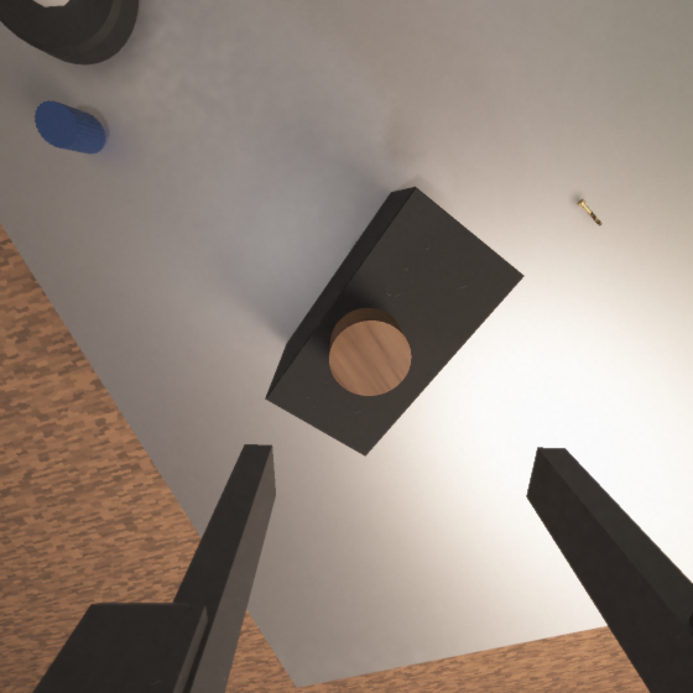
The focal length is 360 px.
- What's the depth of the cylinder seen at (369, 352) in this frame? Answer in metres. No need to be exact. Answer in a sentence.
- Seen from the camera, the cylinder seen at (369, 352) lies at a depth of 0.19 m.
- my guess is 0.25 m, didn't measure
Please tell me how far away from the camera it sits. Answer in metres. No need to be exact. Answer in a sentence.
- Relative to the camera, the cylinder seen at (369, 352) sits at a depth of 0.19 m.
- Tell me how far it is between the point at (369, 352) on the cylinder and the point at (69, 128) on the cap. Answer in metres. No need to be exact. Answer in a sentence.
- Measured in 3D, the distance from the point at (369, 352) on the cylinder to the point at (69, 128) on the cap is 0.24 m.
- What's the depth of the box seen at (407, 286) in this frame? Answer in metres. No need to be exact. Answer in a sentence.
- The box seen at (407, 286) is at a depth of 0.2 m.
